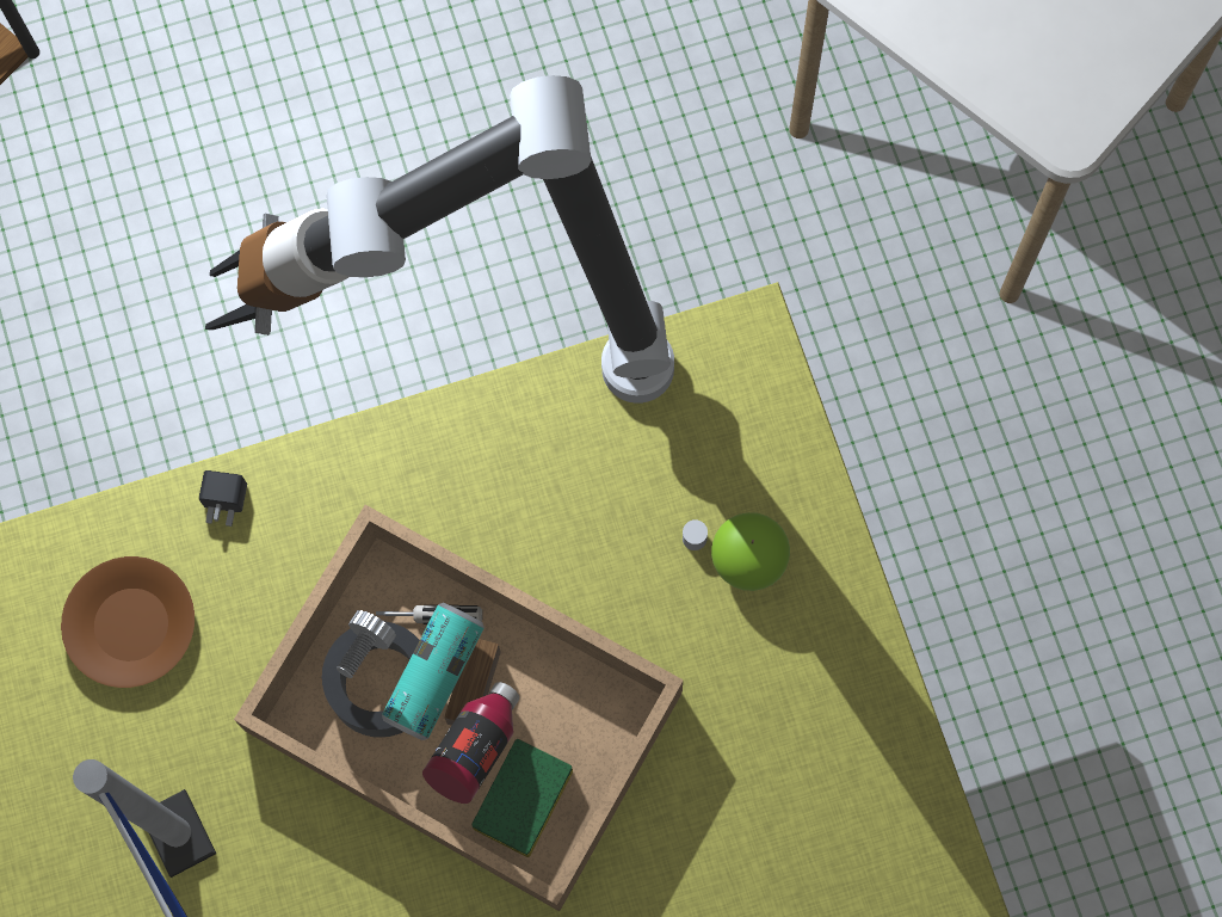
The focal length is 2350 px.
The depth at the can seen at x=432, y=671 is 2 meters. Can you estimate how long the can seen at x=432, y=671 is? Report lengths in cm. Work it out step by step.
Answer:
Depth ≈ 200.0 cm (from the question)
Opposite edges: (403, 729), (462, 612)
Apparent size = √((462 − 403)² + (729 − 612)²) = 131 px
Real size = depth × apparent size ÷ focal length = 200.0 × 131 ÷ 2350 = 11.1 cm
